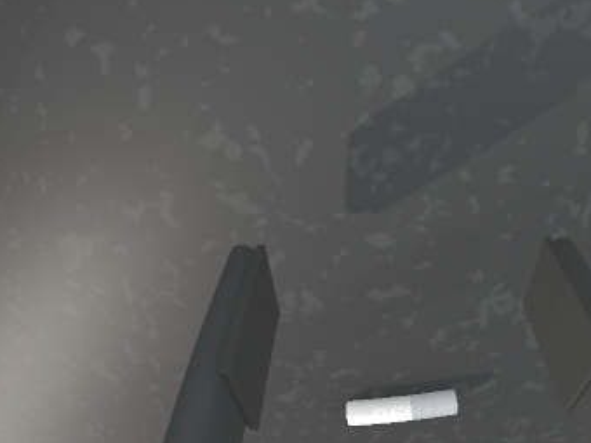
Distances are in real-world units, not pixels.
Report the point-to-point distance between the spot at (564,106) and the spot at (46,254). Roughly 17.7 cm
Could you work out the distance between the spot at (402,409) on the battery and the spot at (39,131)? Roughly 16.1 cm
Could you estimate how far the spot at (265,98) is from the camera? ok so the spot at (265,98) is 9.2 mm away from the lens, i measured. Roughly 9.2 cm. The 9.2 mm figure must have the wrong number or unit.
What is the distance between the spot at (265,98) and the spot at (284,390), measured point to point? Roughly 11.4 cm
